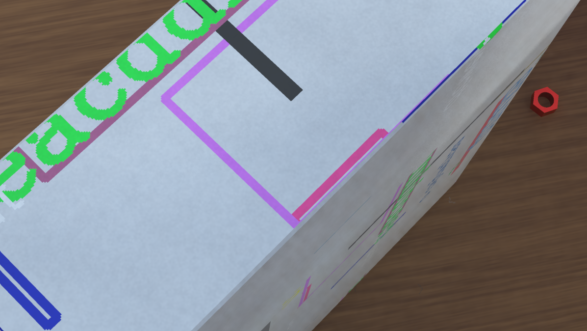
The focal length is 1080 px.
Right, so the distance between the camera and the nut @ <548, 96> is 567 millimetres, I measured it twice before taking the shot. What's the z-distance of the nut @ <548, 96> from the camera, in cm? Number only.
56.7
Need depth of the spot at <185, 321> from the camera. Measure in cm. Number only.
22.4
